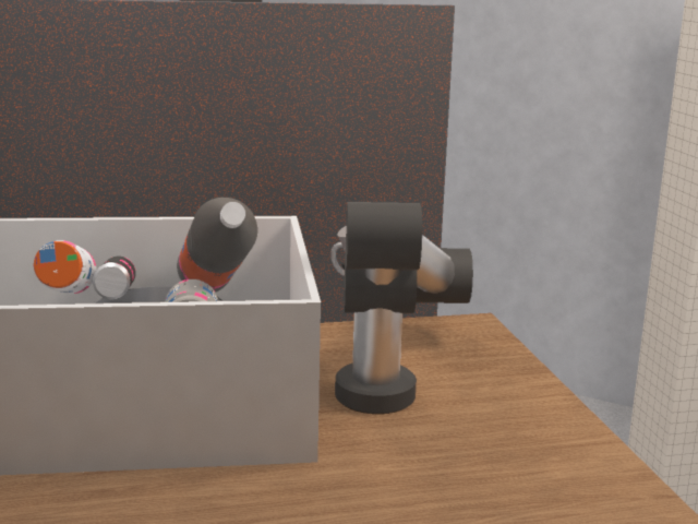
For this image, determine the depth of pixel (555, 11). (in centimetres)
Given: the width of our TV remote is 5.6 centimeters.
around 328 centimeters
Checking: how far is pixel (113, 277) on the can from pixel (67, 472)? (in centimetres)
around 30 centimeters
